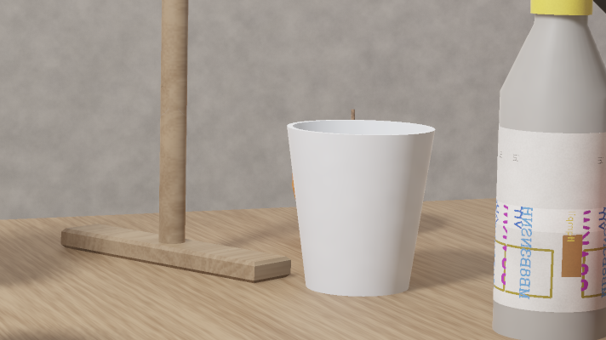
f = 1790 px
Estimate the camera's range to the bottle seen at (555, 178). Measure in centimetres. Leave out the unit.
84.3
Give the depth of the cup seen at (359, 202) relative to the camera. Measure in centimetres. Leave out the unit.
94.5
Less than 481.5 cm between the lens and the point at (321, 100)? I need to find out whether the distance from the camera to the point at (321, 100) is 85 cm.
yep
